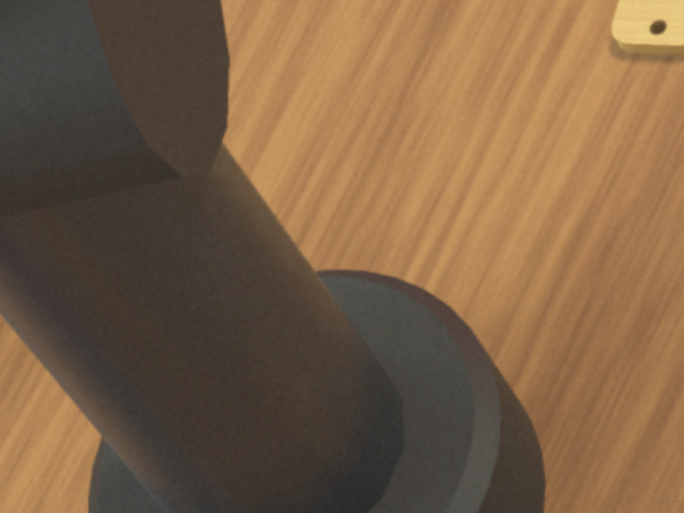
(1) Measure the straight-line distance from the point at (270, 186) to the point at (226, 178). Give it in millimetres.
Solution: 161 mm.
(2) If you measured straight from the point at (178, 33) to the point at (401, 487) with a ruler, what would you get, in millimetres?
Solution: 140 mm.
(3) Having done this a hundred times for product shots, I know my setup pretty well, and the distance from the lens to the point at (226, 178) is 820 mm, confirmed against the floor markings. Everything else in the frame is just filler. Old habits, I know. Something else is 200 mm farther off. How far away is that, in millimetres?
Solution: 1020 mm.
